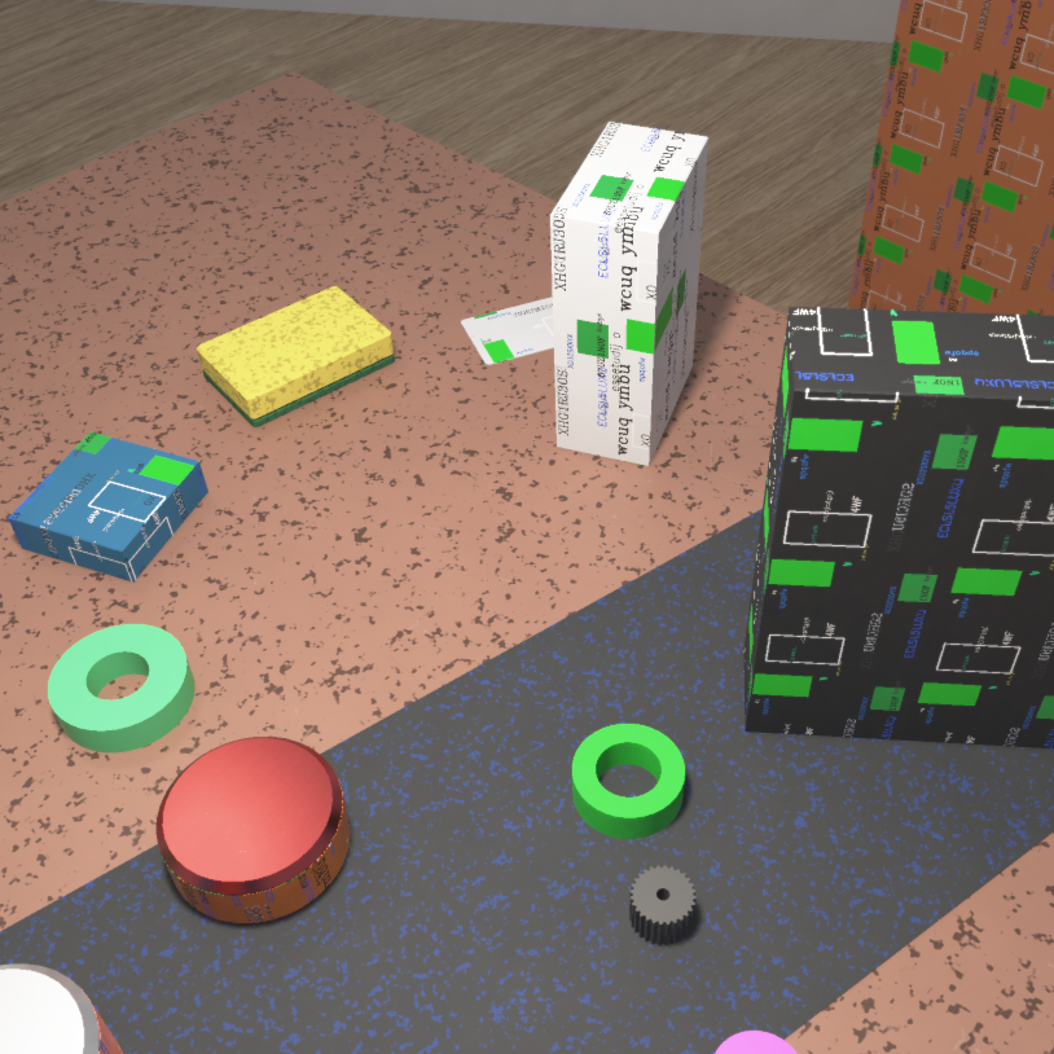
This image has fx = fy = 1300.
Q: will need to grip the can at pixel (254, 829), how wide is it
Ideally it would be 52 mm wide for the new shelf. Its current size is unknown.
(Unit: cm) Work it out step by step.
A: Depth ≈ 59.0 cm
Edge pixels: (167, 868), (341, 791)
Apparent size = sqrt((341 - 167)^2 + (868 - 791)^2) = 190 px
Physical size = depth * apparent size / focal length = 59.0 * 190 / 1300 = 8.6 cm
